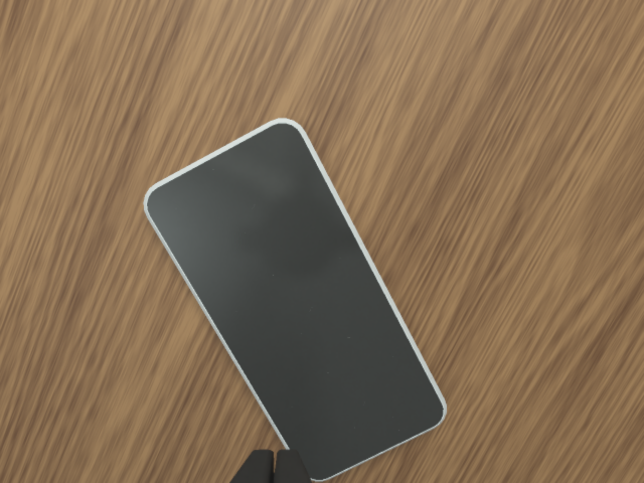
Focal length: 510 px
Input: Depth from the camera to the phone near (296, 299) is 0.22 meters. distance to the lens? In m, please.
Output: 0.22 meters
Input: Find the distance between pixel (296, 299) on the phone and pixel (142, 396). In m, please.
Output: 0.088 meters
